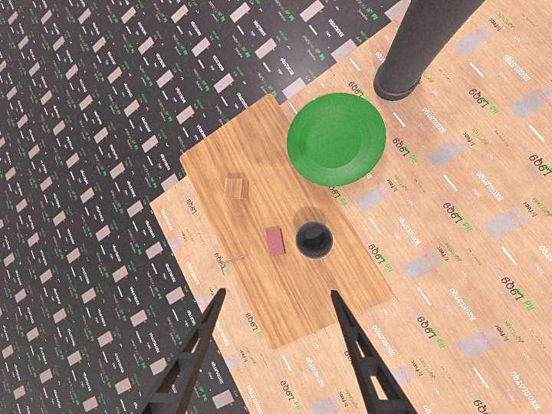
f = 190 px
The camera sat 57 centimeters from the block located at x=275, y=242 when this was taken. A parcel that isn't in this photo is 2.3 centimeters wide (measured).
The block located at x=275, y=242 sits 57 centimeters from the camera.
